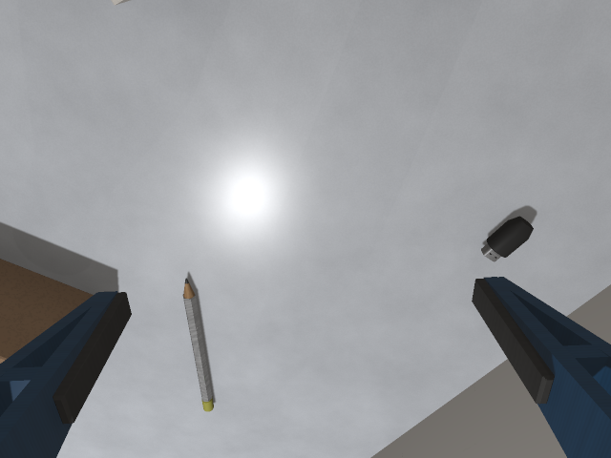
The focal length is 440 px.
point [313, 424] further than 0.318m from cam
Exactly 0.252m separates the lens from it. No.
